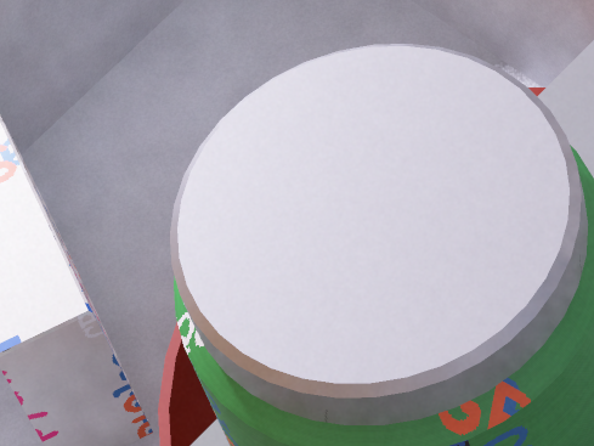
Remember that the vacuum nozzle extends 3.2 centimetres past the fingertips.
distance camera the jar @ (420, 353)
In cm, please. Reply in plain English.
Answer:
Around 58.3 cm.
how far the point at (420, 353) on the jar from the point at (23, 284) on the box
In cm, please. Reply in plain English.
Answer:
Straight line: 26.6 cm.
